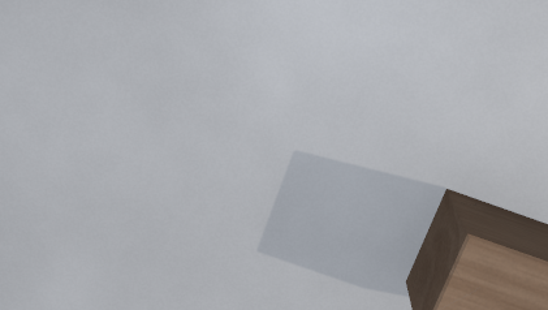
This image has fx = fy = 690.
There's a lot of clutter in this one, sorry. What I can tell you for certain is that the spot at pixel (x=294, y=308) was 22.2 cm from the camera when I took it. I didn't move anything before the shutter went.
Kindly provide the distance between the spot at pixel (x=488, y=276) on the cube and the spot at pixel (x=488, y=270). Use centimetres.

0.2 centimetres

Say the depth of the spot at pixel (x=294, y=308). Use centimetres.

22.2 centimetres

